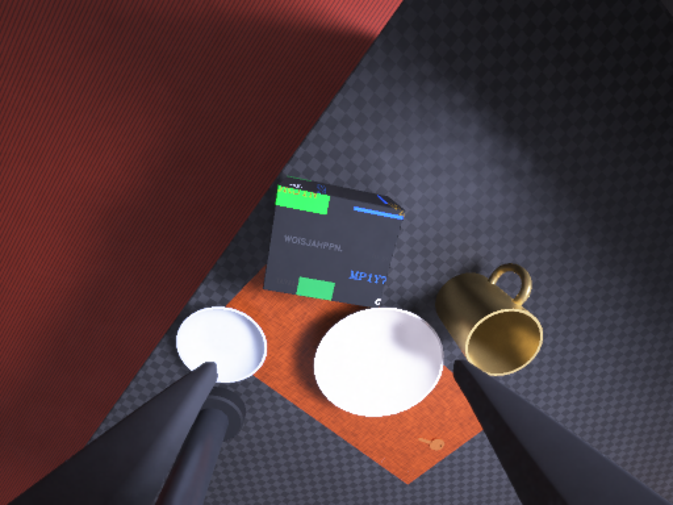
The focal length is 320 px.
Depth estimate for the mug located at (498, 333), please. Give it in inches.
16.5 in.
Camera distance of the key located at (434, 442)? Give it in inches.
20.7 in.
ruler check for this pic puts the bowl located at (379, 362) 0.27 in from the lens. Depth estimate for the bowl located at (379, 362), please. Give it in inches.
0.27 in can't be right. It looks like about 18.5 in.
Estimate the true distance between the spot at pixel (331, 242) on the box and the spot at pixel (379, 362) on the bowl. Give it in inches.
9.3 in.
